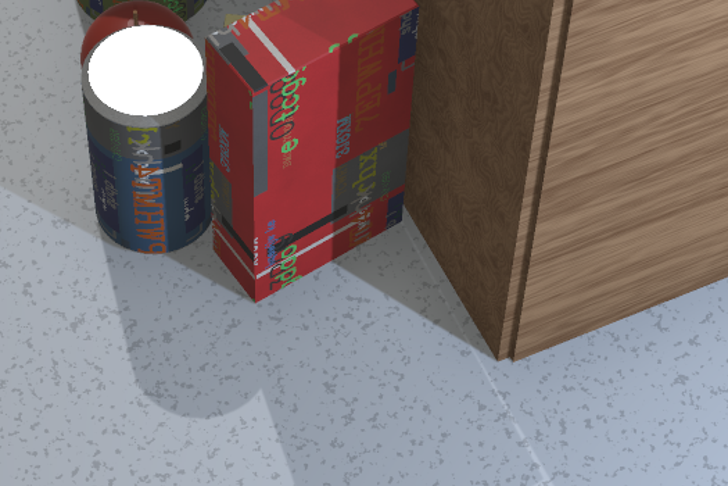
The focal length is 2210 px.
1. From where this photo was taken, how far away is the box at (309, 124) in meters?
It's roughly 1.076 m from the lens.
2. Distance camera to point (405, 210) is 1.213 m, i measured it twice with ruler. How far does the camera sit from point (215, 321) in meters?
The camera is 1.169 m from point (215, 321).
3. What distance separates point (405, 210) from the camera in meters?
Using the given value, 1.213 m.
